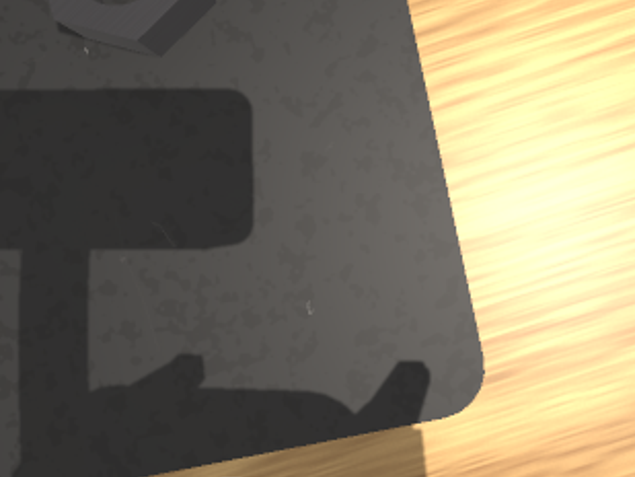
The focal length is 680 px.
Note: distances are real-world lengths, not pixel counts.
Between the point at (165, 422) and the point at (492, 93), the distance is 126 millimetres.
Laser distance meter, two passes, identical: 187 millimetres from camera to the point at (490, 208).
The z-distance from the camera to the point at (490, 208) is 187 millimetres.
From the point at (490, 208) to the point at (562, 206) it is 20 millimetres.
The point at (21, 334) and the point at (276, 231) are 75 millimetres apart.
